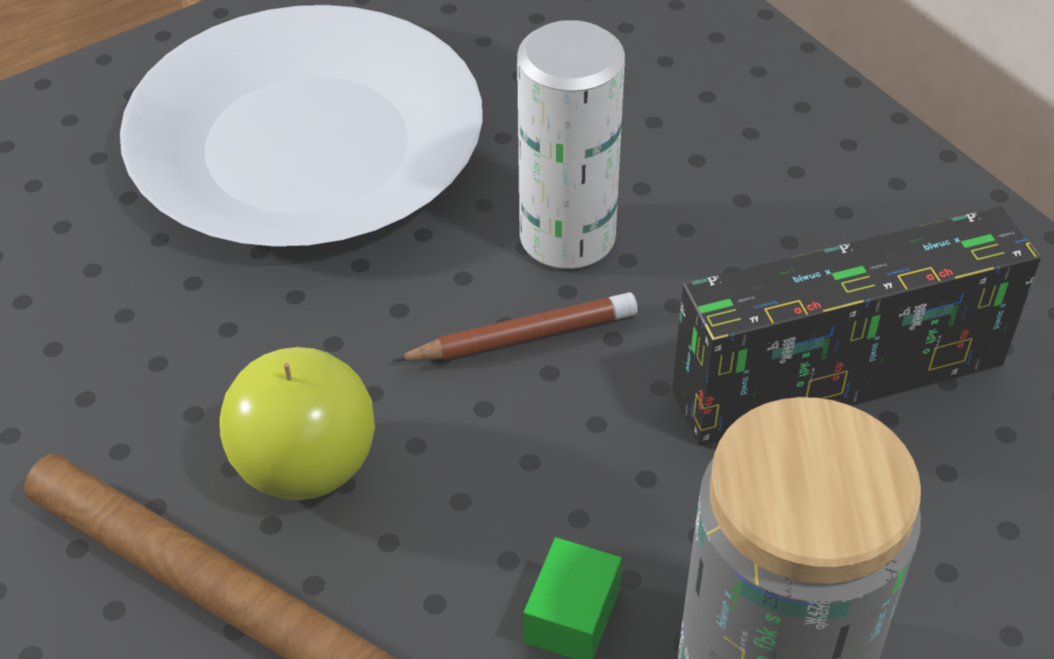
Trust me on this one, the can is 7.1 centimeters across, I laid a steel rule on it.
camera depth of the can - 107.4 centimeters
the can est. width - 7.1 centimeters
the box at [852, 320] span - 24.8 centimeters
